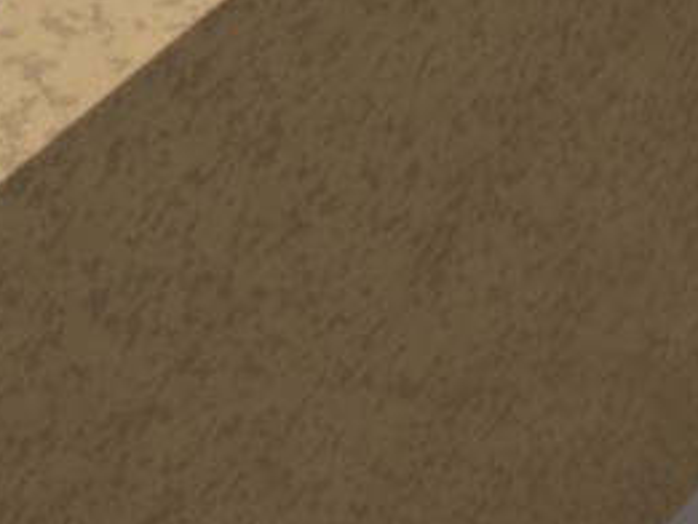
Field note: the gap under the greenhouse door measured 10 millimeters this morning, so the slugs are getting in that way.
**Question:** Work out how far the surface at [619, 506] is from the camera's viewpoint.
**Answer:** 350 millimeters.

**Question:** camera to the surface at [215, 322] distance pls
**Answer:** 211 millimeters.

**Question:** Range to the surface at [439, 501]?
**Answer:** 285 millimeters.

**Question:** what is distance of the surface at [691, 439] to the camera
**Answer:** 363 millimeters.

